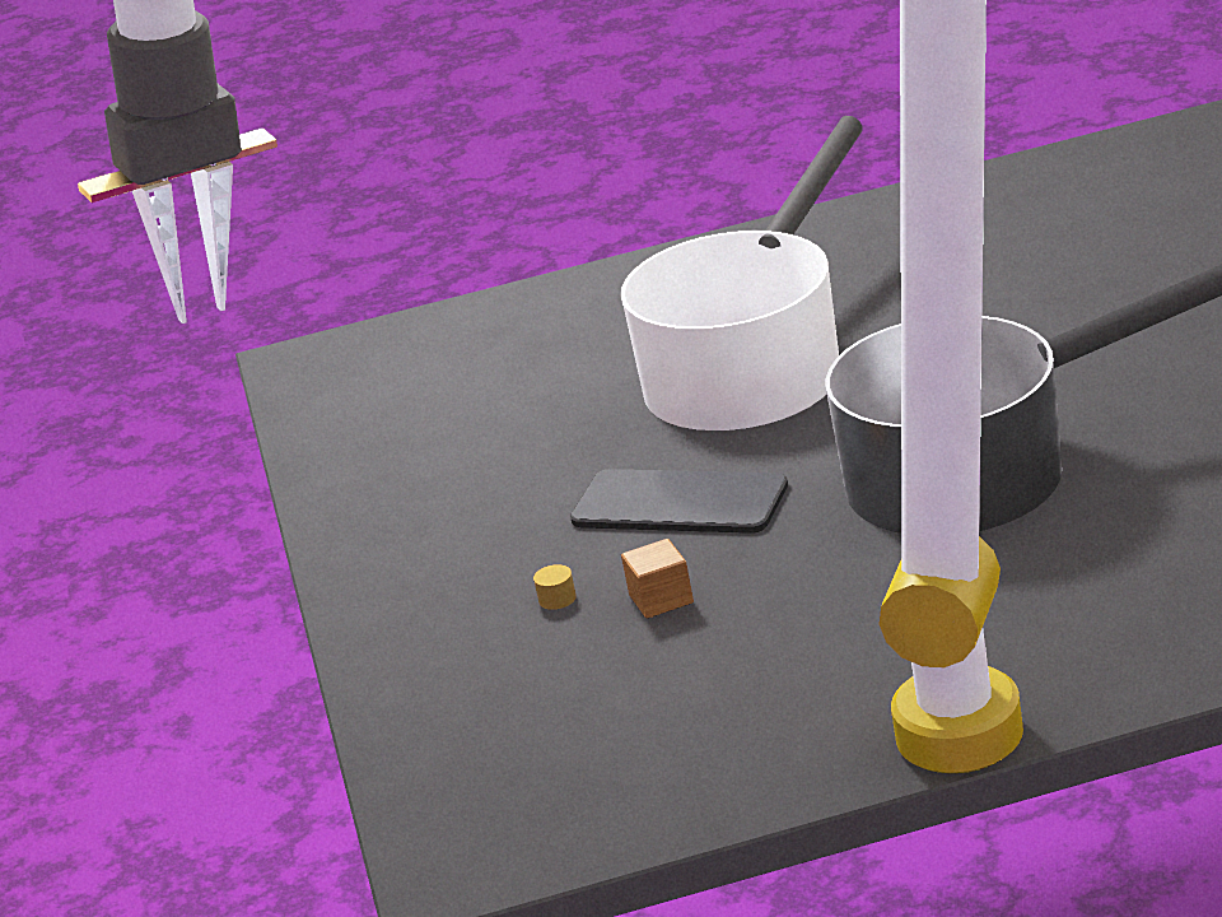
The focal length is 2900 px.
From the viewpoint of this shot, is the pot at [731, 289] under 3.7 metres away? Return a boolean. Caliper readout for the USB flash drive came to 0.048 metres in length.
True.
